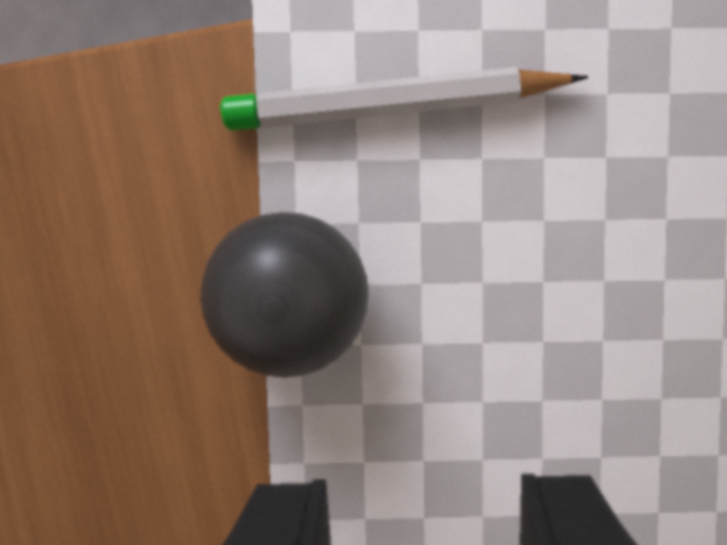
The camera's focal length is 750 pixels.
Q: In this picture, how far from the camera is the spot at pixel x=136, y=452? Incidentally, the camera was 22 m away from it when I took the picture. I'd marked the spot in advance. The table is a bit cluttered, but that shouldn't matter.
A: About 22.4 cm, going by the photo. Is 22 m a typo?
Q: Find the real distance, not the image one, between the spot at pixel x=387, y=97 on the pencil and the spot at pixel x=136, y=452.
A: 12.6 cm
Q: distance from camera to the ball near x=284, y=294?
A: 17.3 cm
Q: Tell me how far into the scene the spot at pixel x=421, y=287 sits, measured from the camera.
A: 21.4 cm
